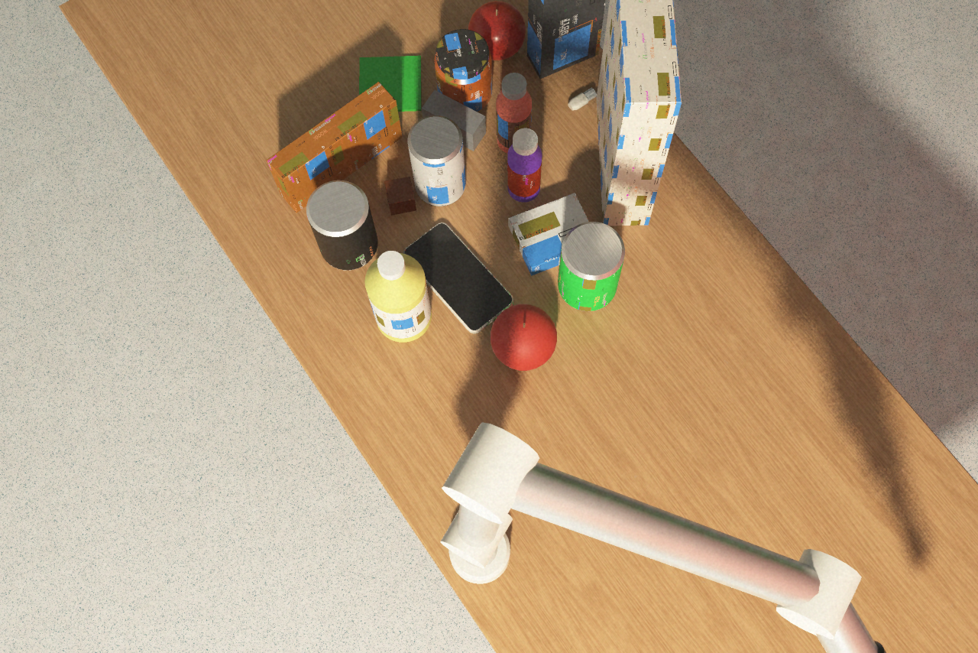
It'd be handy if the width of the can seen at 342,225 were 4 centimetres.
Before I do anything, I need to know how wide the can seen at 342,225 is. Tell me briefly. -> Around 7 centimetres, I'd say.
